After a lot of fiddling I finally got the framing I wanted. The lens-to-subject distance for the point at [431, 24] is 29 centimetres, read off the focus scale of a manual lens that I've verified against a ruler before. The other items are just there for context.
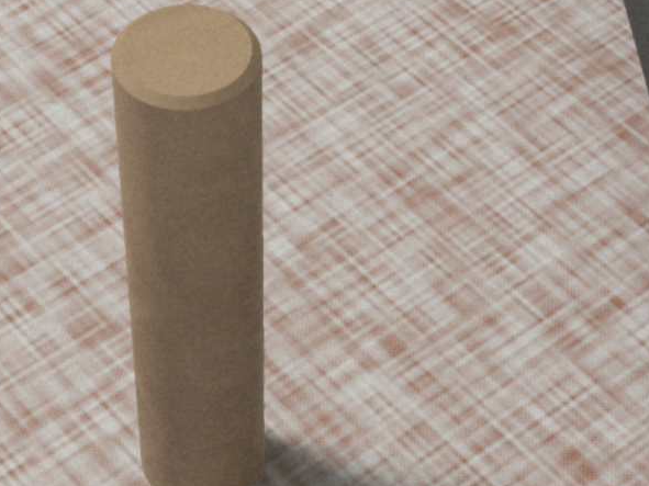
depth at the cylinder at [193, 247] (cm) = 20.6
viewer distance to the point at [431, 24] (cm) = 29
